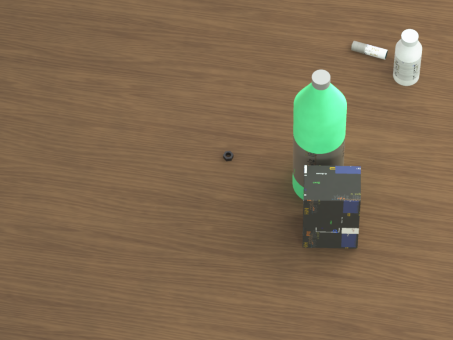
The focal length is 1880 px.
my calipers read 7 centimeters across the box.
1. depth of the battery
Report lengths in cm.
257 centimeters
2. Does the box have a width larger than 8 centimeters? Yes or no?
no
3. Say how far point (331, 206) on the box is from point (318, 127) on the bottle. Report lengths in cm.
10 centimeters
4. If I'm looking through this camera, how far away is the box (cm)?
232 centimeters
